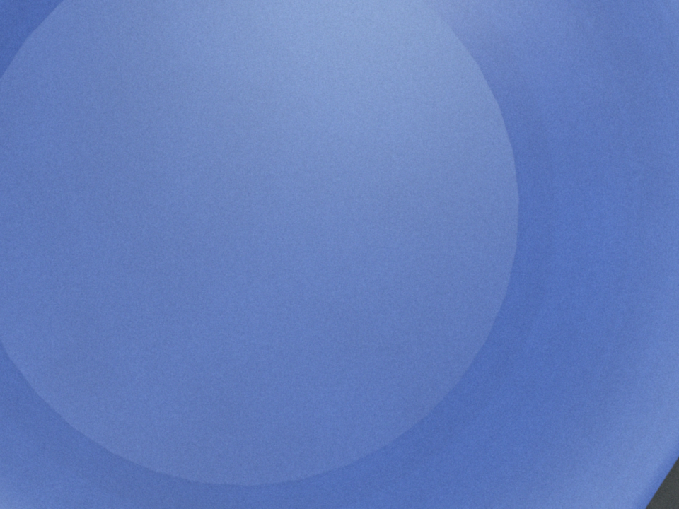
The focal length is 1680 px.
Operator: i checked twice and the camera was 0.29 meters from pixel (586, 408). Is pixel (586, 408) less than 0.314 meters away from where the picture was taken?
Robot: Yes.
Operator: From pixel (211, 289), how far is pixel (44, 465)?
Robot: I get 0.043 meters.
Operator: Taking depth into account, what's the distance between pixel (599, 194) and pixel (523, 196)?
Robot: 0.014 meters
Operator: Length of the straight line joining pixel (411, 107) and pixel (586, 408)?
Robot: Straight line: 0.061 meters.
